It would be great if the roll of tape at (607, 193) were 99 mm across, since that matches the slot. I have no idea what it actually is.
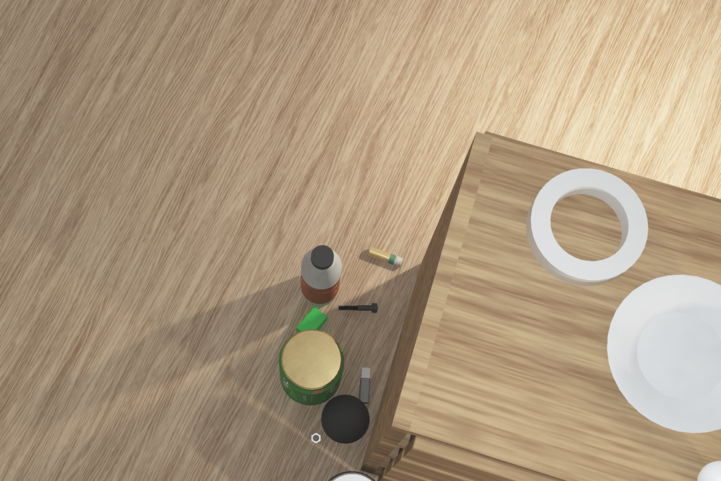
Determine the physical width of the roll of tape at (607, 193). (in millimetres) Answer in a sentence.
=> The roll of tape at (607, 193) has a width of 113 mm.
